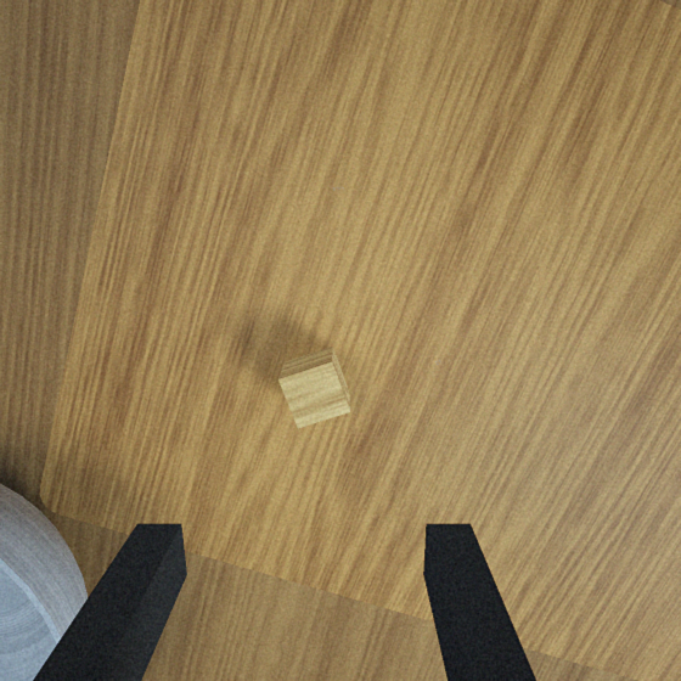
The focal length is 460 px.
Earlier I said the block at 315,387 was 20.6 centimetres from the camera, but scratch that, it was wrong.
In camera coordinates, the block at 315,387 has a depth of 20.9 centimetres.
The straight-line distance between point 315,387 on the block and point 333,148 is 10.8 centimetres.
